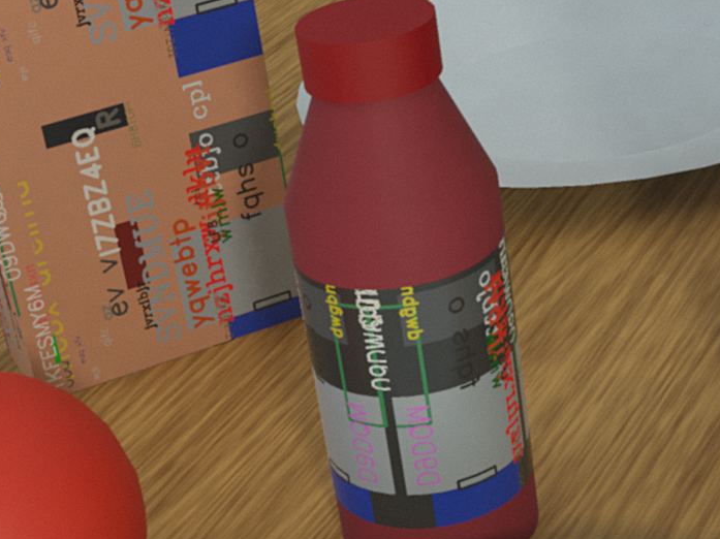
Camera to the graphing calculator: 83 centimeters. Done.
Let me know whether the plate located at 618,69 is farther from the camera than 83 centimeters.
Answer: no
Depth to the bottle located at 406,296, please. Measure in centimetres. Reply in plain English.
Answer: The depth of the bottle located at 406,296 is 40 centimeters.
